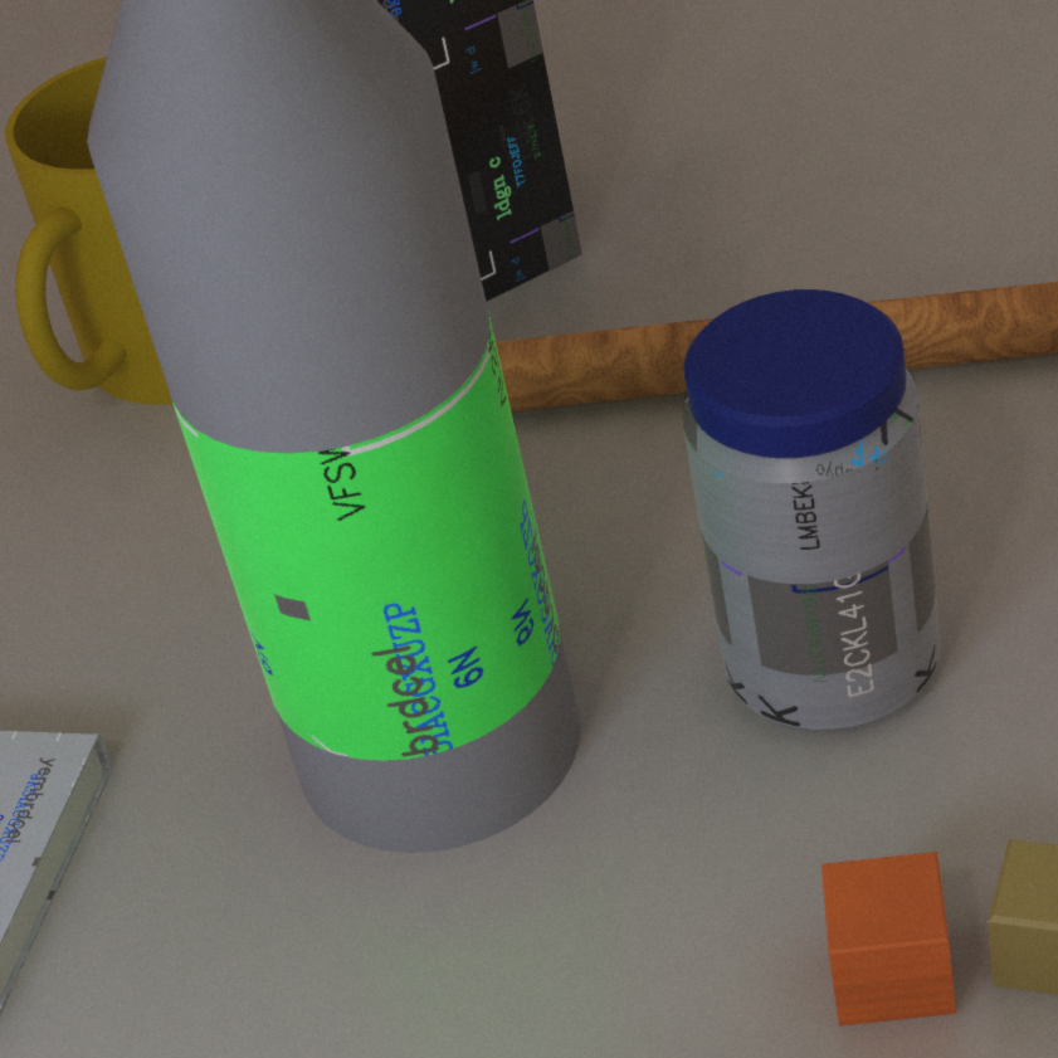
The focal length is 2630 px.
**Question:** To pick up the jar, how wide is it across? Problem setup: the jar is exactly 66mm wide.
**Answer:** 66mm

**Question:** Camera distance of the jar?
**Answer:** 736mm.

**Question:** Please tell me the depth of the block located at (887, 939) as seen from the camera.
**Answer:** It's 698mm away.

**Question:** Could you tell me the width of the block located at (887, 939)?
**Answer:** 31mm wide.

